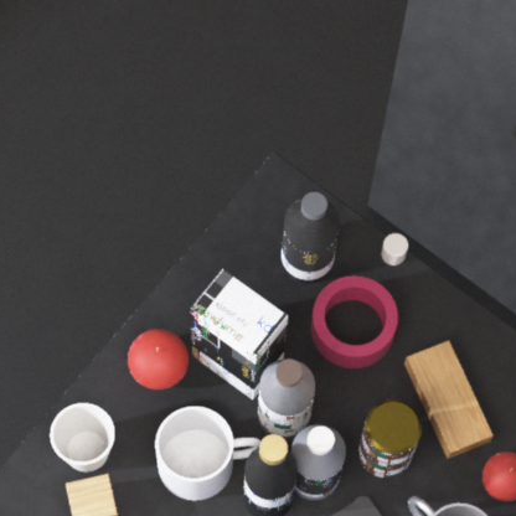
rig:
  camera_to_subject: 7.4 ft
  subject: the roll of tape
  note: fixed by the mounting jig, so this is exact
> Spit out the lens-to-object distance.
7.4 ft.
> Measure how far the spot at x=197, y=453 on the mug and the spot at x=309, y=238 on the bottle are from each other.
Around 1 ft.
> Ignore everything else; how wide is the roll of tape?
Around 0.3 ft.
